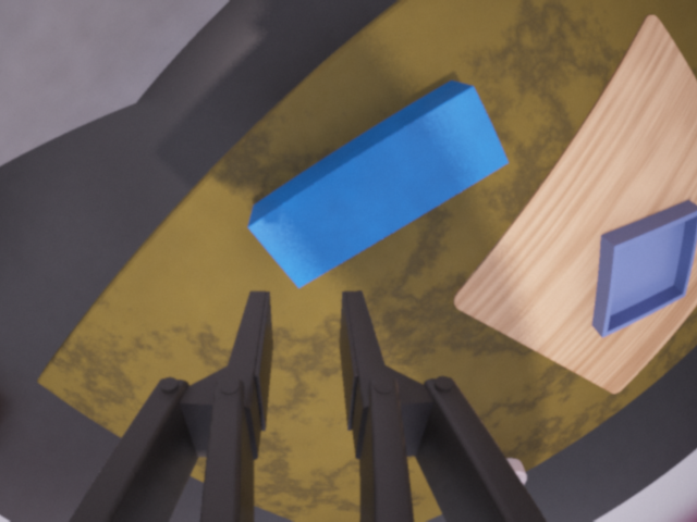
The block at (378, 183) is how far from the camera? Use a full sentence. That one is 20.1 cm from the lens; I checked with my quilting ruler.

The distance from the camera to the block at (378, 183) is 20.1 cm.

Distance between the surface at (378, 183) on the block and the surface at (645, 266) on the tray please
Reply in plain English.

Straight-line distance, the surface at (378, 183) on the block to the surface at (645, 266) on the tray: 26.8 cm.

